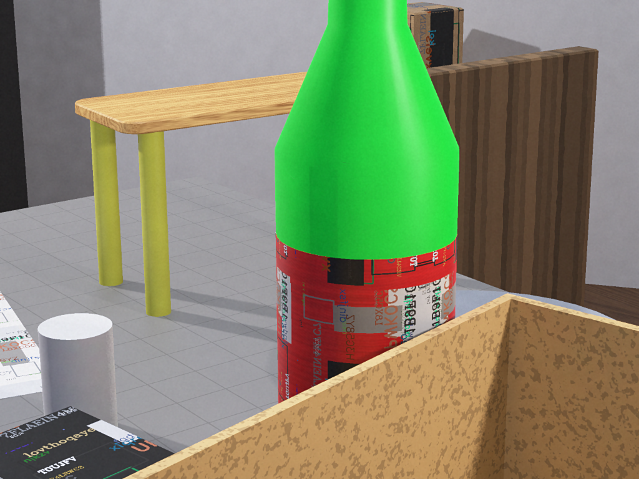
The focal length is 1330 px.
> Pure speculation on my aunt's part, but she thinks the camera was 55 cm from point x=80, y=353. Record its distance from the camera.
Approx. 68.5 cm.
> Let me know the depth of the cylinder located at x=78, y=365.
Approx. 68.7 cm.
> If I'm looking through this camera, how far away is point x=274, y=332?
Approx. 85.8 cm.
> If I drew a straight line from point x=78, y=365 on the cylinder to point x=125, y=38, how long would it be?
Approx. 338.8 cm.
